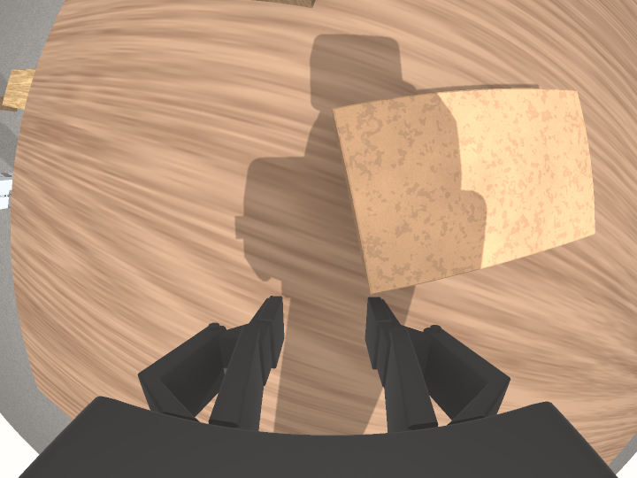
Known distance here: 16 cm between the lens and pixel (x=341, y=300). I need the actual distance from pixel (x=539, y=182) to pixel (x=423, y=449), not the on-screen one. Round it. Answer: Approximately 12 cm.
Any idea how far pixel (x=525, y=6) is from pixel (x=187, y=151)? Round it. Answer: Approximately 25 cm.
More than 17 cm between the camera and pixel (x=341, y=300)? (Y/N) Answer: N.
